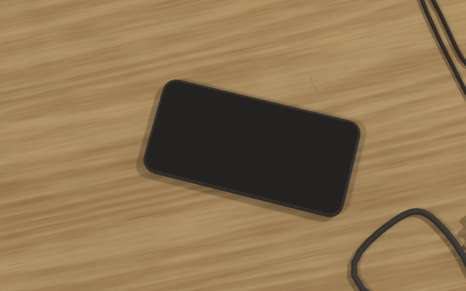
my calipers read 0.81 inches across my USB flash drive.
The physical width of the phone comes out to 3 inches.
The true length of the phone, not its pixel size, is 6 inches.
